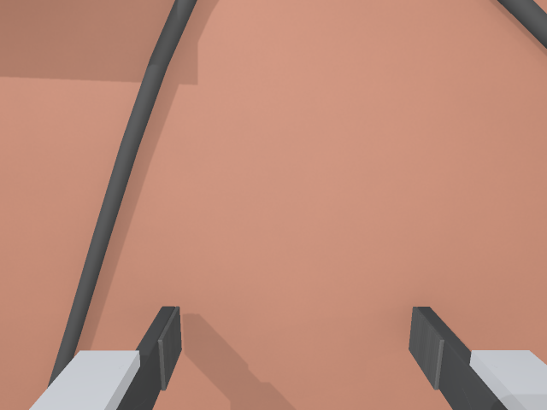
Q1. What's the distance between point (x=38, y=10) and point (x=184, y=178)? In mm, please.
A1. About 67 mm.

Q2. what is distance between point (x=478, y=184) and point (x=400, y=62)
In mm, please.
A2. About 47 mm.

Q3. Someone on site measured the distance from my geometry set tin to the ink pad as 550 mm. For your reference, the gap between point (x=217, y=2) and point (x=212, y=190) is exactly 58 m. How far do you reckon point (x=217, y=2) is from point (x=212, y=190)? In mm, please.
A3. About 58 mm, going by the photo. Is 58 m a typo?

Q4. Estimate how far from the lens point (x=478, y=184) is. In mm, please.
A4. About 115 mm.

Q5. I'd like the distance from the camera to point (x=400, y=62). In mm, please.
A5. About 108 mm.

